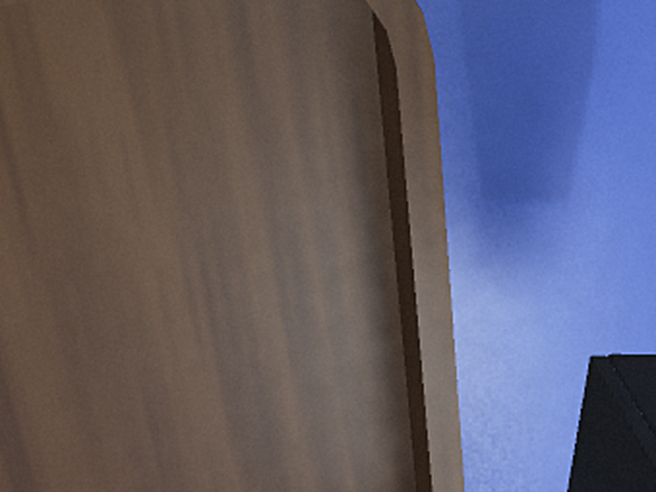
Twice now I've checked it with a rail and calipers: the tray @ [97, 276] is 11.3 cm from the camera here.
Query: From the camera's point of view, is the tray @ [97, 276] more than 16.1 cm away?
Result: No.
